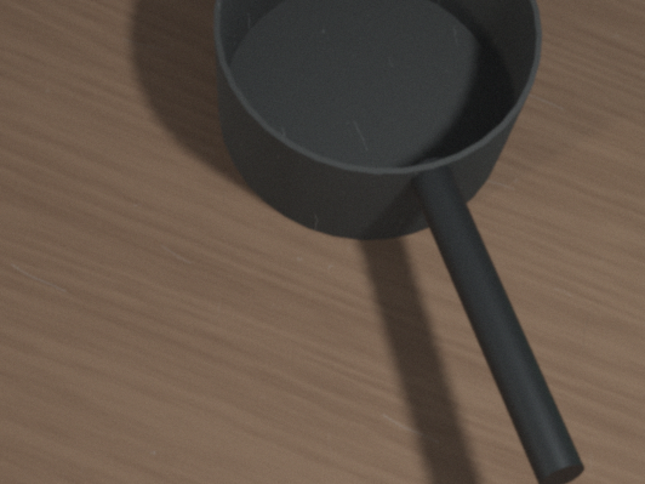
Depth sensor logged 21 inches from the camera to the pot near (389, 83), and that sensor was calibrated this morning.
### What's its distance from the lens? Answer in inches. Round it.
21

